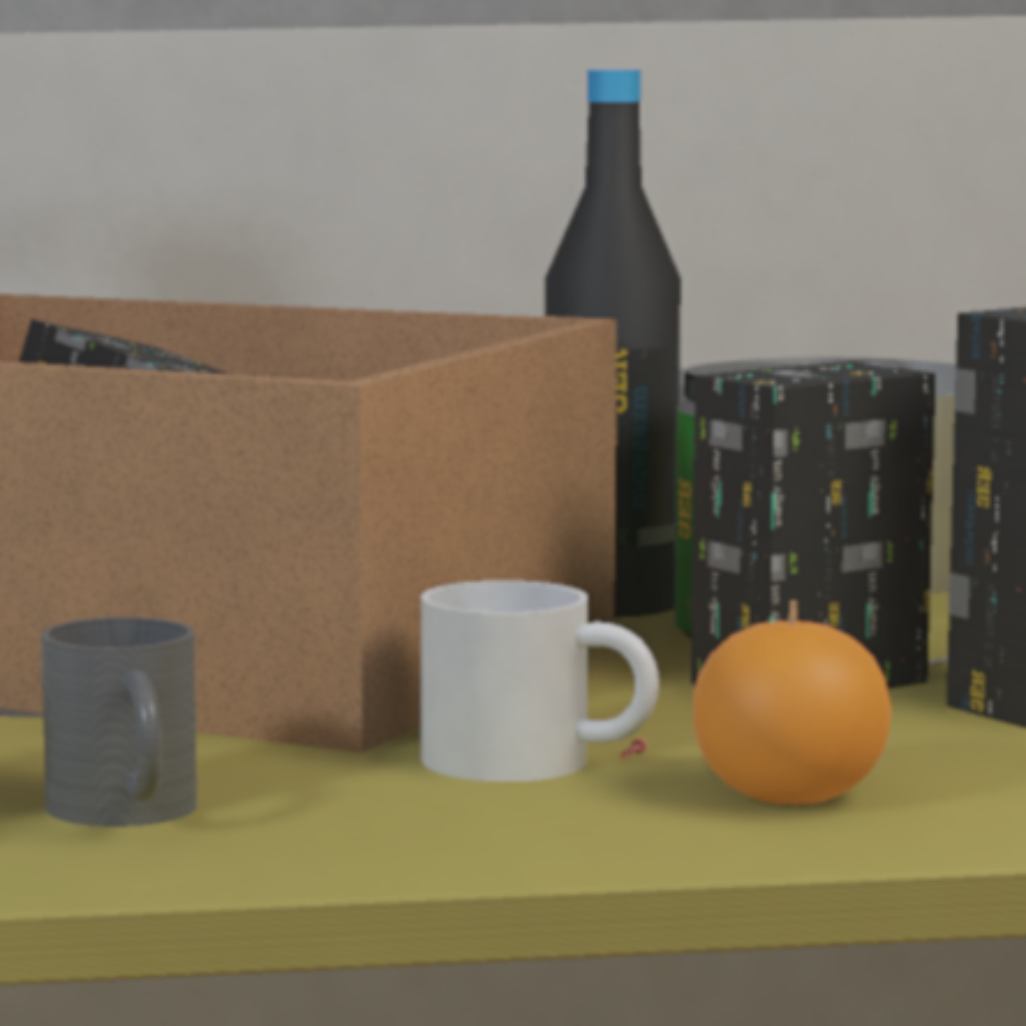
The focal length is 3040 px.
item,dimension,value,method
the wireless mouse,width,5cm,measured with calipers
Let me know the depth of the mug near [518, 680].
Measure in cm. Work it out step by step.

True span ≈ 10.3 cm
Endpoints: (424, 681), (657, 681)
Span in the image = 657 − 424 = 233 px
Distance from the camera = focal length × true span / span in the image = 3040 × 10.3 / 233 = 134.4 cm
